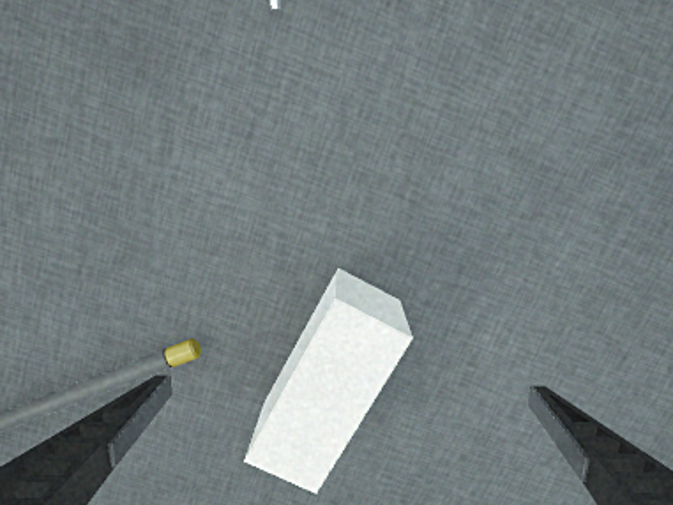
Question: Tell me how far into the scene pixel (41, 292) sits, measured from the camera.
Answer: 21 centimetres.

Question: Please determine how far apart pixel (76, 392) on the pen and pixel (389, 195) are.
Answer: 16.7 centimetres.

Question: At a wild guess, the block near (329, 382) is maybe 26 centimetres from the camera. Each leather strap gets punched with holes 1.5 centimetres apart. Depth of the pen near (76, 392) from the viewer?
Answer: 21 centimetres.

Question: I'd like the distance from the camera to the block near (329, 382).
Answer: 16.5 centimetres.

